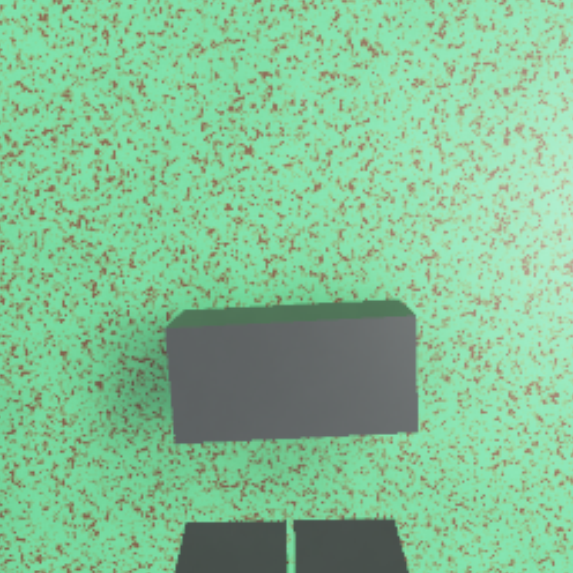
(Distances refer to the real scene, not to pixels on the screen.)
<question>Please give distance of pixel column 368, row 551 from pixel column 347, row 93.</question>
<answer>Estimated: 15 cm.</answer>
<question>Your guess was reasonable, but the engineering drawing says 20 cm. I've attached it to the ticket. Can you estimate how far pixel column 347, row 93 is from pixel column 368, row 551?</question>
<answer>20 cm</answer>
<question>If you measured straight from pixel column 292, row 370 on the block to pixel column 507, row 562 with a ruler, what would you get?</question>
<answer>I get 12.5 cm.</answer>
